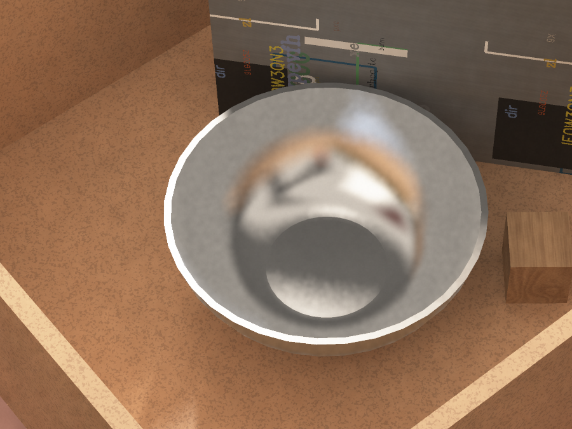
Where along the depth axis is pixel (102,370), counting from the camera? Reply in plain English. It's roughly 75.3 cm from the lens.
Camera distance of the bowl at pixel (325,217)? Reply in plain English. 79.3 cm.
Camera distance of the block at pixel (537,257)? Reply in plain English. Maybe 74.7 cm.
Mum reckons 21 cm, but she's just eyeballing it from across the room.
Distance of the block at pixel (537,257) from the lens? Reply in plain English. Roughly 74.7 cm.
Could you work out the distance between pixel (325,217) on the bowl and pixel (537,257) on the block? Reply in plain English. Close to 10.3 cm.
